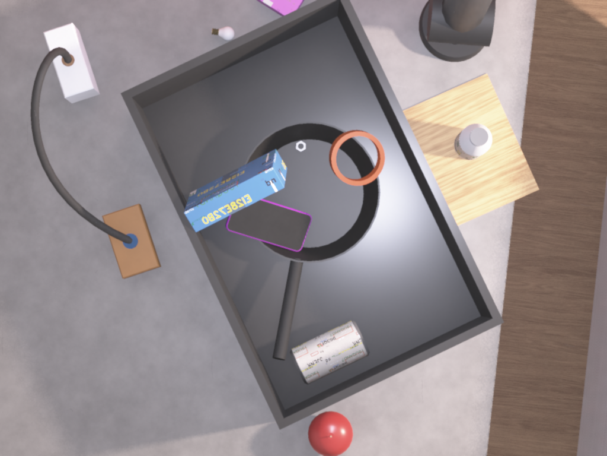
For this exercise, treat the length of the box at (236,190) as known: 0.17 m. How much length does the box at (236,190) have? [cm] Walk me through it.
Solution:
Real size = 17.0 cm, as given
There's nothing to calculate: the length is 17.0 cm.
